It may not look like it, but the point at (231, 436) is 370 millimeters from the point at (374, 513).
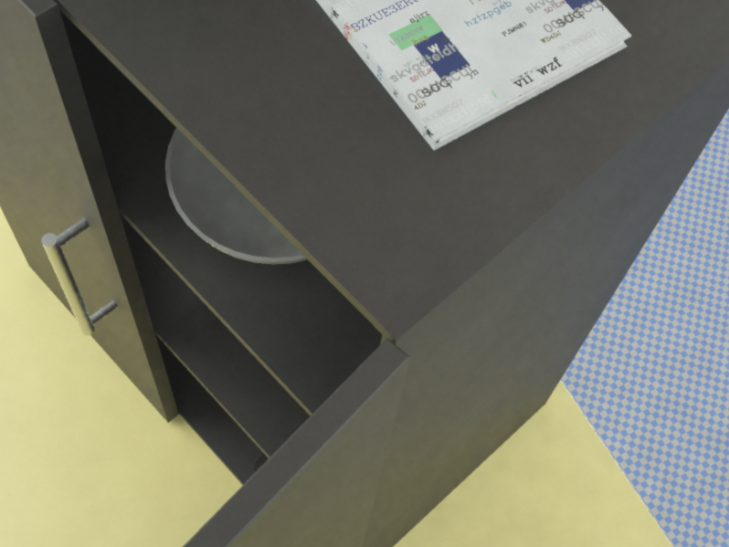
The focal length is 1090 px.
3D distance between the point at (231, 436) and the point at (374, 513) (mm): 370
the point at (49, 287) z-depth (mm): 1313
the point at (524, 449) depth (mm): 1274
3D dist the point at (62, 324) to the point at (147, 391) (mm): 162
